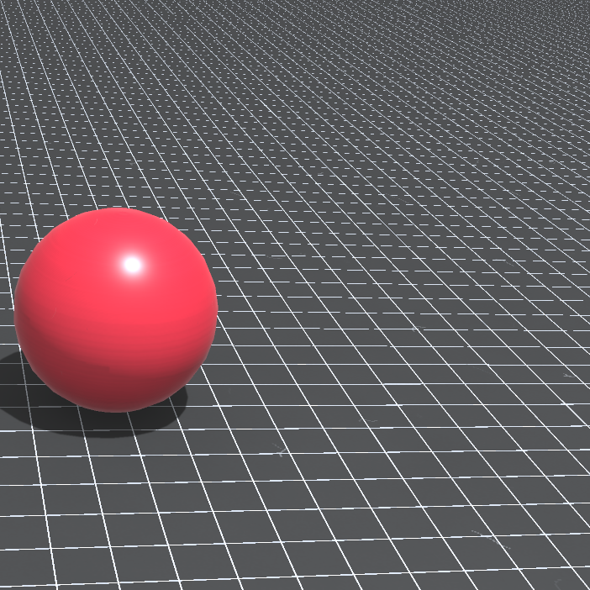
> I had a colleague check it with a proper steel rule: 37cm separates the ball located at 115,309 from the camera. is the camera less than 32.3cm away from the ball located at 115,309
No.
